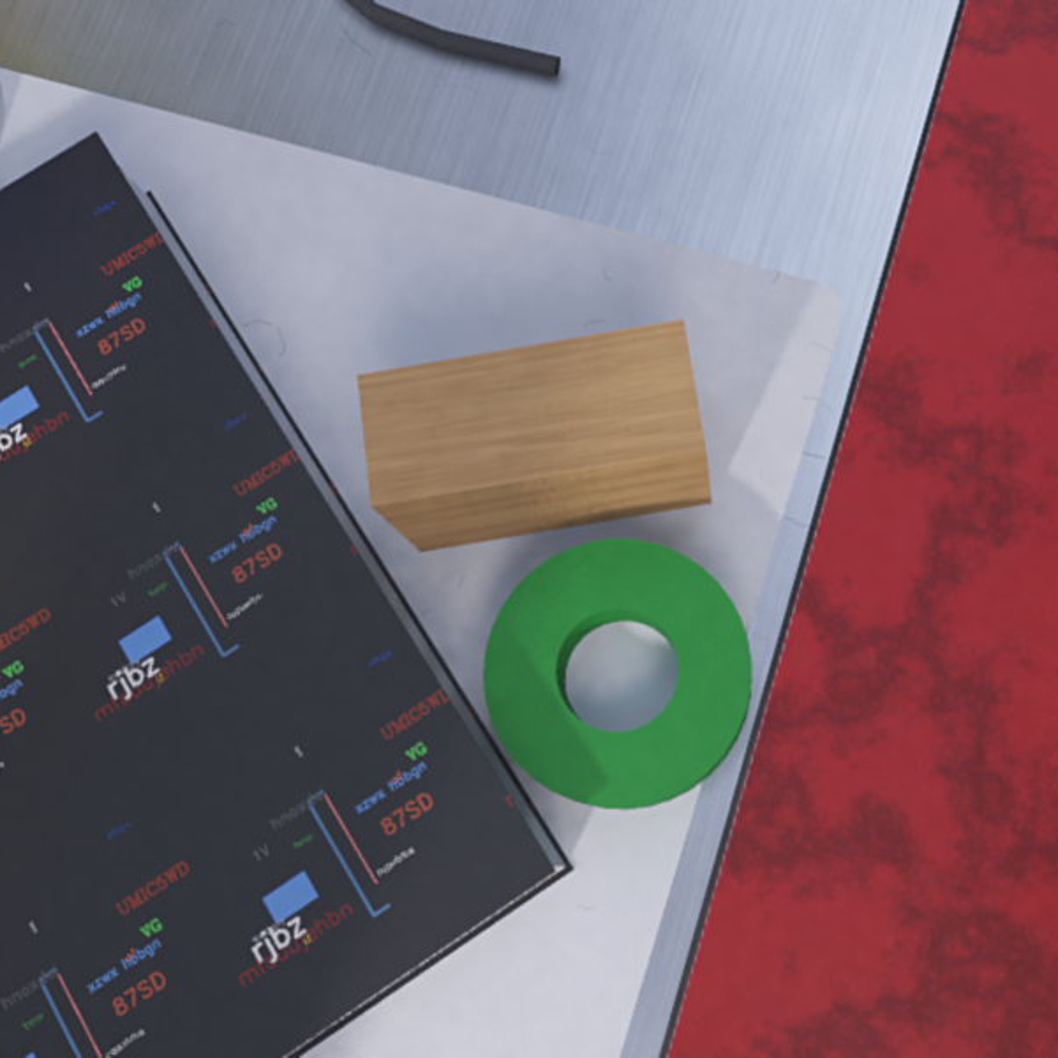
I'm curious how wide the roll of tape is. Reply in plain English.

The width across the roll of tape works out to 69 millimetres.

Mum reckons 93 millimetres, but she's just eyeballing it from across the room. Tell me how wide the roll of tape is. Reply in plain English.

The roll of tape has a width of 69 millimetres.

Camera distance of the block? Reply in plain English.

Measured from the camera, the block is 330 millimetres away.

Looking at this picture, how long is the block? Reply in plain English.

Along its longest axis, the block measures 83 millimetres.

